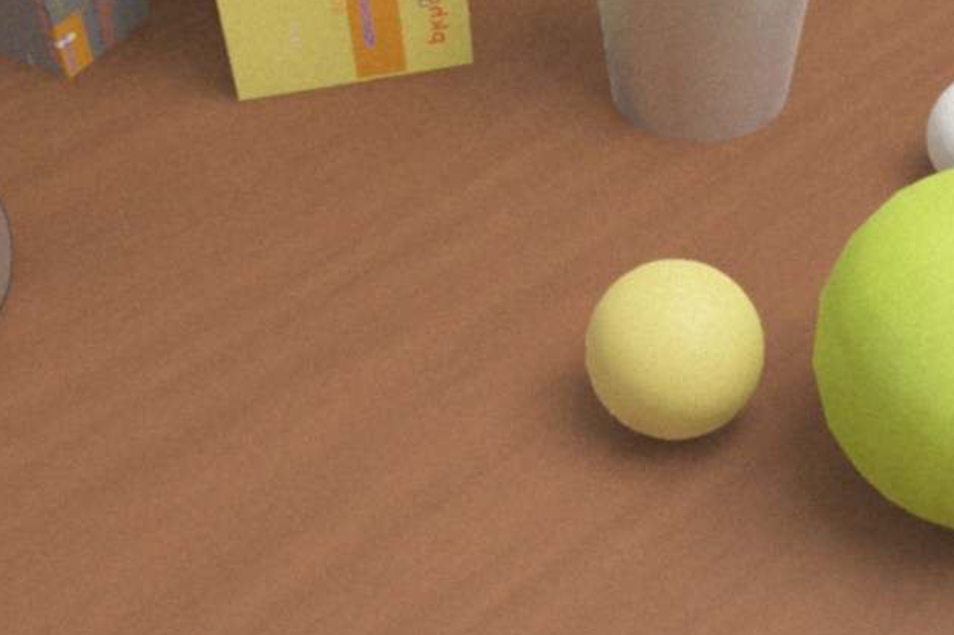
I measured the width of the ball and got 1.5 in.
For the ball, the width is 1.5 in.
